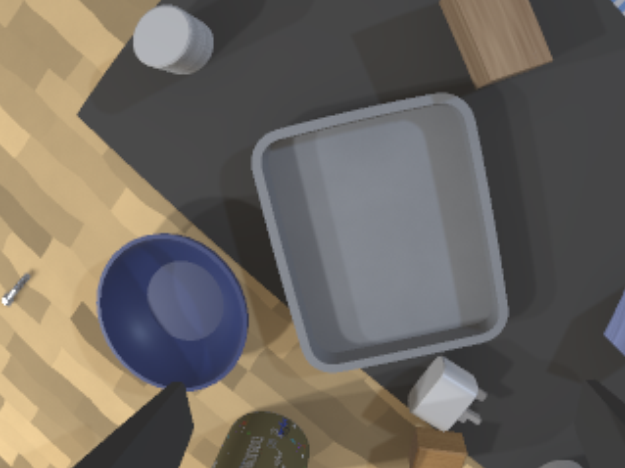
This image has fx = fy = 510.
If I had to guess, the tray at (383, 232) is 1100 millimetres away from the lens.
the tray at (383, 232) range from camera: 331 millimetres
